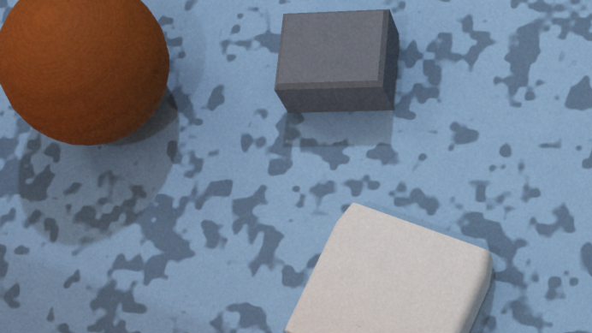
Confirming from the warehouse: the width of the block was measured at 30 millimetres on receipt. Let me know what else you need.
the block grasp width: 30 millimetres
